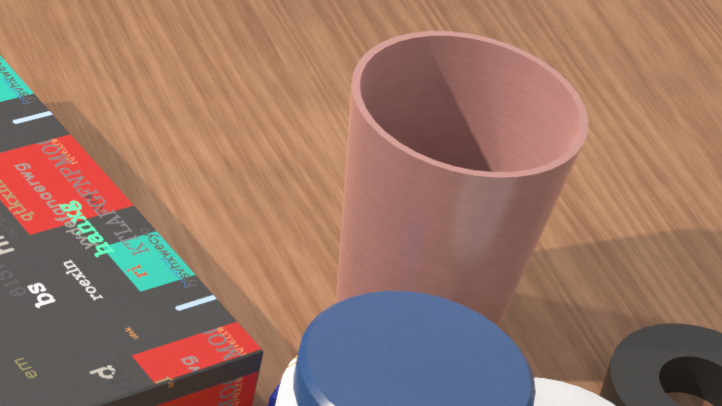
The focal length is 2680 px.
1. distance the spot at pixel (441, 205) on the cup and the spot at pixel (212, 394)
106 mm
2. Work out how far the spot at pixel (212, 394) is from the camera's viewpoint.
955 mm
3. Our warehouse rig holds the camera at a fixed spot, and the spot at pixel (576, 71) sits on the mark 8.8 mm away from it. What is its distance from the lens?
That 8.8 mm doesn't fit this picture. I'd estimate 1206 mm.
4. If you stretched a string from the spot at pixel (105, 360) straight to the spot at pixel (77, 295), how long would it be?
35 mm
